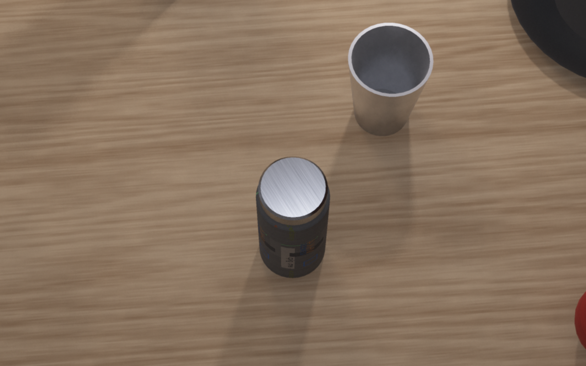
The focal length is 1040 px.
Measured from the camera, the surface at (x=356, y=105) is 994 mm away.
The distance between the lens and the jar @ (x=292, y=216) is 836 mm.
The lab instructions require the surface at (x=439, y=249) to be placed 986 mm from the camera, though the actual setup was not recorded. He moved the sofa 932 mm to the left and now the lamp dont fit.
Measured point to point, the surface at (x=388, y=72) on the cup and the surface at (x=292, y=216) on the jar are 247 mm apart.
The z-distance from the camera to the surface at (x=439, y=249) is 981 mm.
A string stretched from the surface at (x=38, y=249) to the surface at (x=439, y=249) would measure 377 mm.
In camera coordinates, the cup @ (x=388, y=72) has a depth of 1020 mm.
